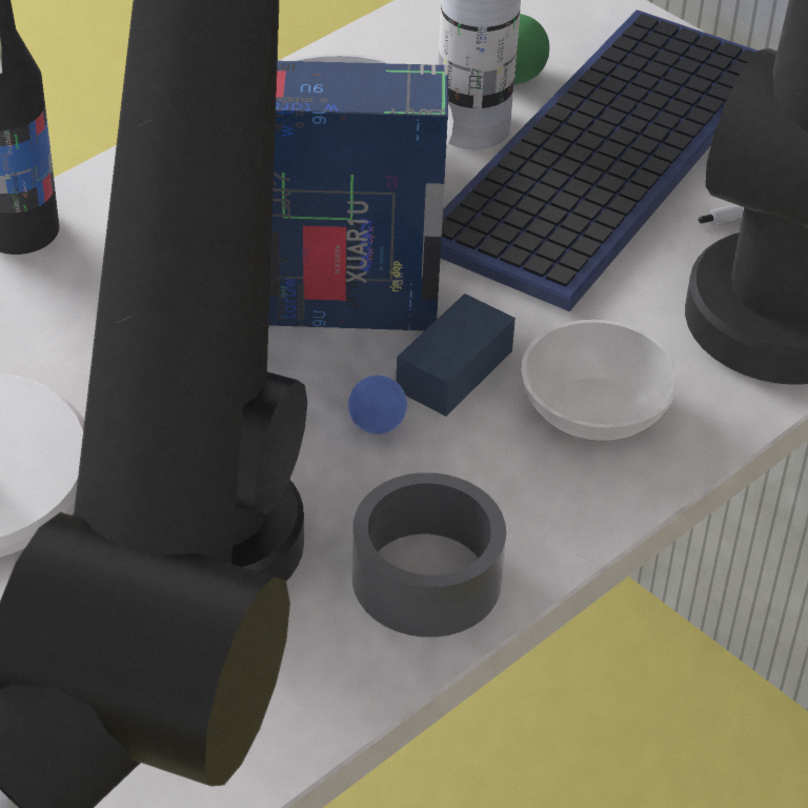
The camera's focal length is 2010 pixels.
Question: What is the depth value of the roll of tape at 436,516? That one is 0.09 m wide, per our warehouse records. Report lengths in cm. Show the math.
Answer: Physical size ≈ 9.0 cm (from the question)
Edge pixels: (352, 554), (503, 554)
Size in the image = 503 - 352 = 151 px
Distance = focal length · physical size / size in the image = 2010 · 9.0 / 151 = 119.8 cm
